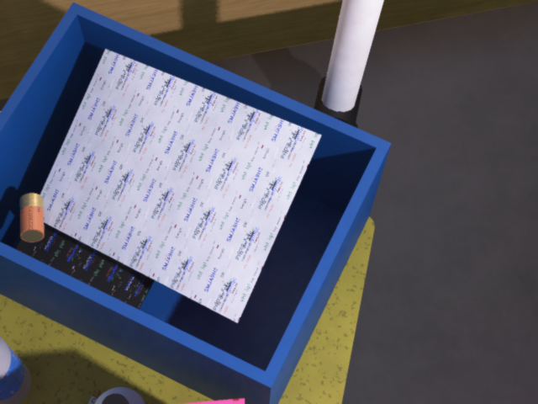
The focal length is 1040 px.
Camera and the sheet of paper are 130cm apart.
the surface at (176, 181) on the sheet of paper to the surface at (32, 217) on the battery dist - 19.8cm
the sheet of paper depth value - 130cm
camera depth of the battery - 133.6cm
